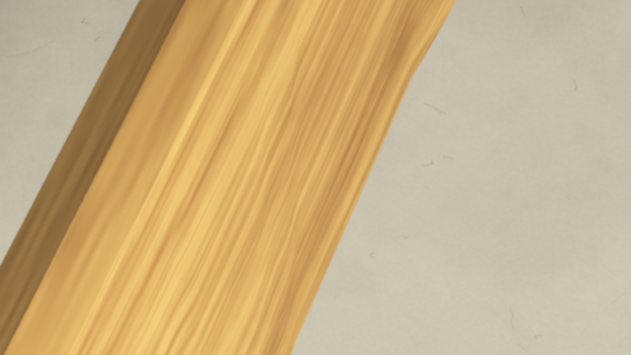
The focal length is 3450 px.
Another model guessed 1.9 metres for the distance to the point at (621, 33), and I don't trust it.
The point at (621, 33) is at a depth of 0.793 metres.
